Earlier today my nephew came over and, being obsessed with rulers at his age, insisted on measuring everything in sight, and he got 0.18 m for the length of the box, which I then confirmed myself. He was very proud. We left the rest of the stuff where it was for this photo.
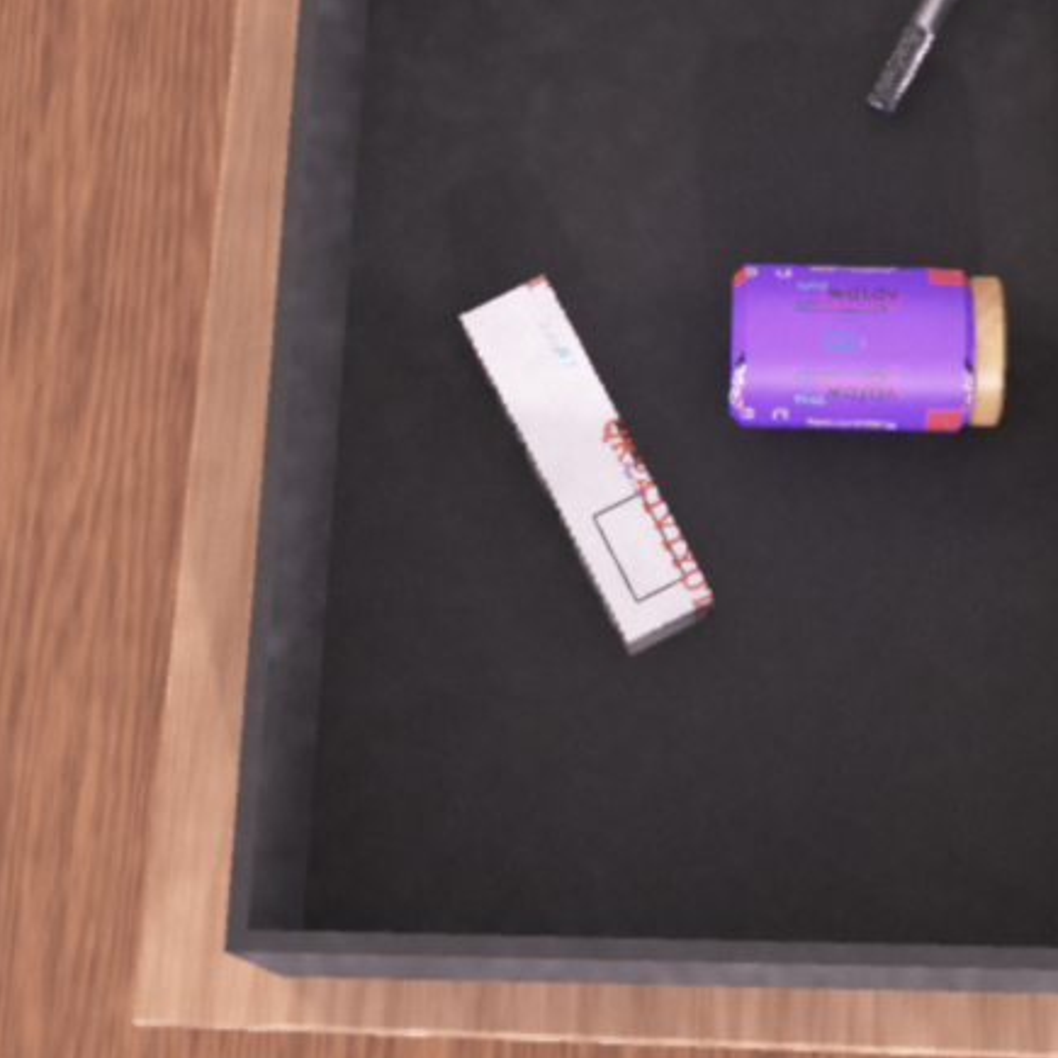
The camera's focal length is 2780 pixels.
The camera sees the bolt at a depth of 1.4 m.
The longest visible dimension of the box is 0.18 m.
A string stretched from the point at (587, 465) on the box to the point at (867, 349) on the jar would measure 0.14 m.
